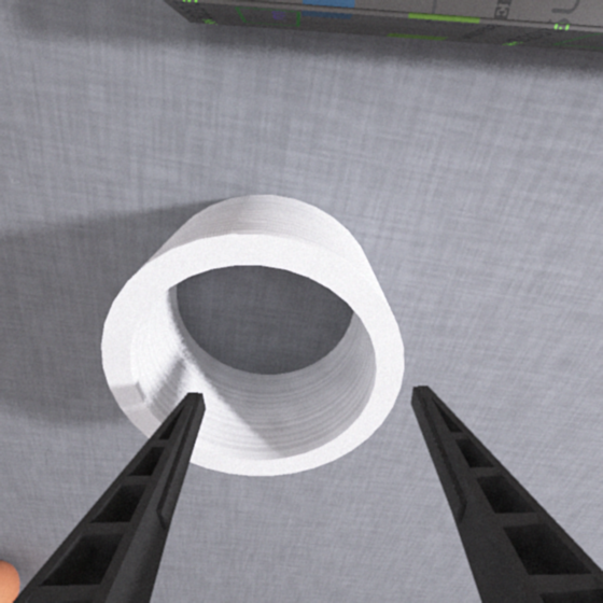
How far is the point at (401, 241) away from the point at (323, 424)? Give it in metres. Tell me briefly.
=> I'd say 0.077 meters.
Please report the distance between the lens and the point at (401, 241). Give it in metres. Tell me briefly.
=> Looks like 0.144 meters.
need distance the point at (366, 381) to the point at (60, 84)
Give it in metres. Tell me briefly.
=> Looks like 0.14 meters.
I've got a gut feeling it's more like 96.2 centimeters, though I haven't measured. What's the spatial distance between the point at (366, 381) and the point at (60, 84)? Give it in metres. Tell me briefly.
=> It's about 0.14 meters.
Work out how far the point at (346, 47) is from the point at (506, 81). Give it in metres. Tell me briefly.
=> About 0.054 meters, straight-line.
